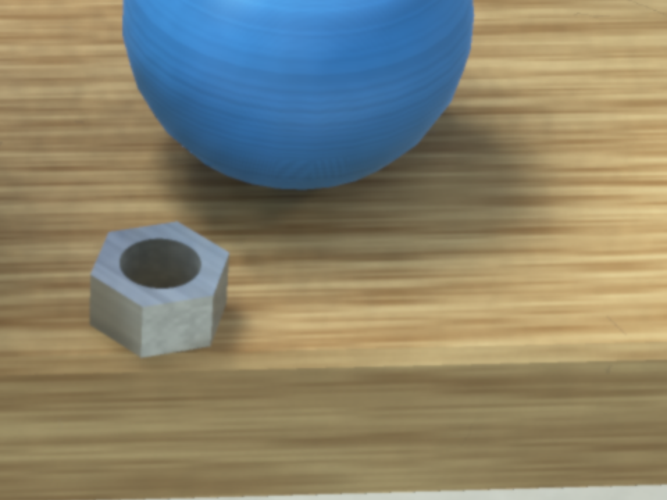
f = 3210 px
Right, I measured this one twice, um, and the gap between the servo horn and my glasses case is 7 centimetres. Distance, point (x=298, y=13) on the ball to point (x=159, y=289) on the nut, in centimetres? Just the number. 4.7
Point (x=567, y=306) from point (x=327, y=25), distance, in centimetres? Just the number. 6
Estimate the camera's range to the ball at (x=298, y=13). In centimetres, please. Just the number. 48.9
